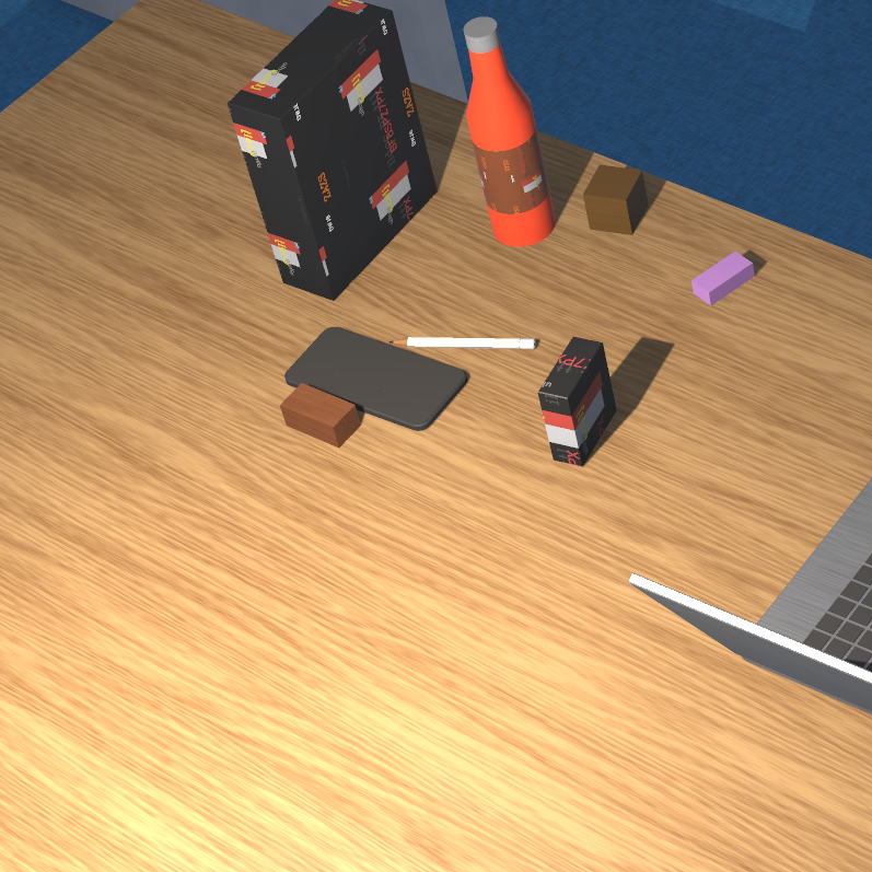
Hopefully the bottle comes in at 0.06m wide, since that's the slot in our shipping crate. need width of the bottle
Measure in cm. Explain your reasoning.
Depth ≈ 245.6 cm
Edge pixels: (472, 138), (535, 124)
Apparent span = √((535 - 472)² + (138 - 124)²) = 65 px
Focal length ≈ 2730 px
Actual span = depth × apparent span / focal length = 245.6 × 65 / 2730 = 5.8 cm
